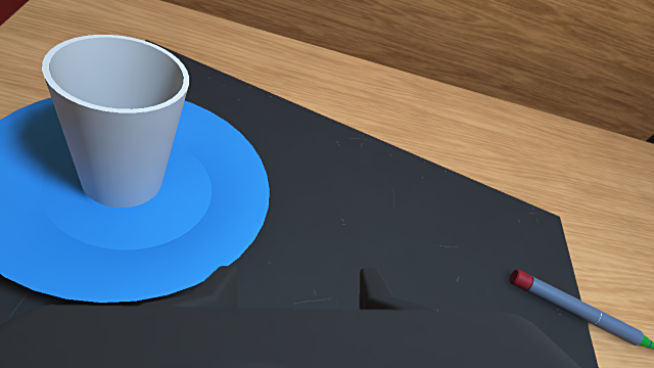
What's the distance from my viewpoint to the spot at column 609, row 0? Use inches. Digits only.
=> 25.7
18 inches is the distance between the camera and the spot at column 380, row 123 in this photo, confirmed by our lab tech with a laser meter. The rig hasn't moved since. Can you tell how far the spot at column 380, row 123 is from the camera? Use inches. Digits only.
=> 18
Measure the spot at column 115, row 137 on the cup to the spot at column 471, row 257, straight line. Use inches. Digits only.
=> 11.3
